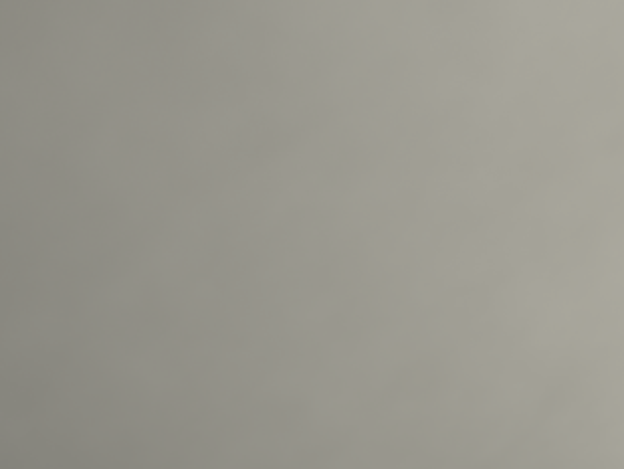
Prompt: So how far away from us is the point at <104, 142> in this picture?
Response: The depth of the point at <104, 142> is 9 inches.

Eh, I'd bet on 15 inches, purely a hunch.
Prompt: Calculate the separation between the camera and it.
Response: Relative to the camera, the point at <104, 142> sits at a depth of 9 inches.

